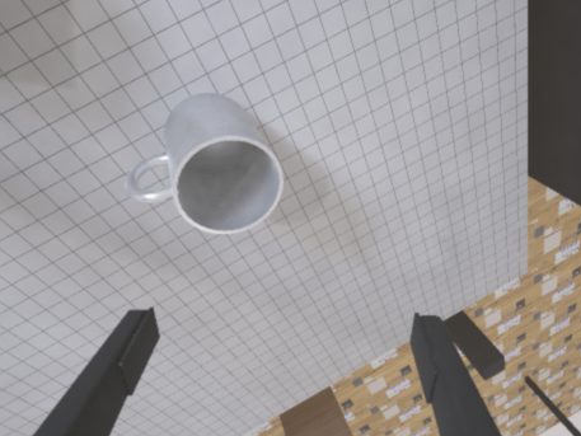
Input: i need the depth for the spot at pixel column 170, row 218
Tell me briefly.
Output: It's 16.6 in away.
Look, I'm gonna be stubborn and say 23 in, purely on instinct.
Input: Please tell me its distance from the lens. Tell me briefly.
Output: I'd estimate 16.6 in.
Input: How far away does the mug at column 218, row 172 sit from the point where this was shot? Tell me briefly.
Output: It's 16 in away.
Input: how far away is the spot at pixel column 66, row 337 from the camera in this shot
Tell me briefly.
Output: That's 18.3 in.
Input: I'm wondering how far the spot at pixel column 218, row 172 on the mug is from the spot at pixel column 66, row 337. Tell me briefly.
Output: The distance is about 10.5 in.
